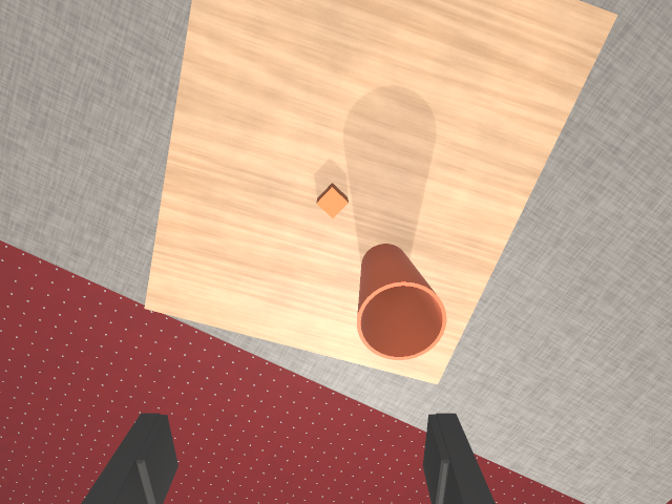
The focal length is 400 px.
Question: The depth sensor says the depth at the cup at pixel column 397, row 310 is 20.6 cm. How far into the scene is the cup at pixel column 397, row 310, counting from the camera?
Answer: No need to estimate: it's 20.6 cm.

